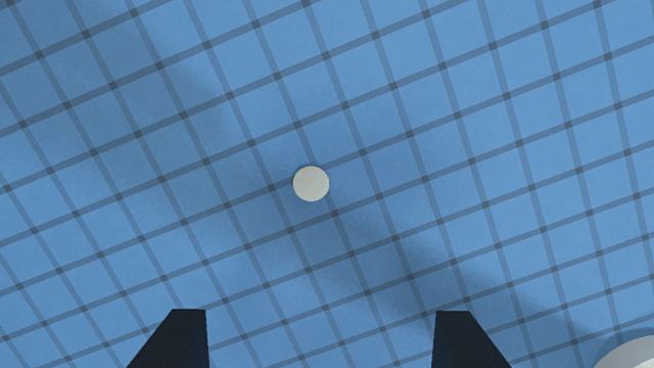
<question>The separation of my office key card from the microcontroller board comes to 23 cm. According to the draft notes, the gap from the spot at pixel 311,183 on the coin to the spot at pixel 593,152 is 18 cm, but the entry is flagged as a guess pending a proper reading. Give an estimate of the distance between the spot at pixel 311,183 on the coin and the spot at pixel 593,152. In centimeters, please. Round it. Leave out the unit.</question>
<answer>16</answer>
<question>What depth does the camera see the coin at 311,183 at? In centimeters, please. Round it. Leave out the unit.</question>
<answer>23</answer>
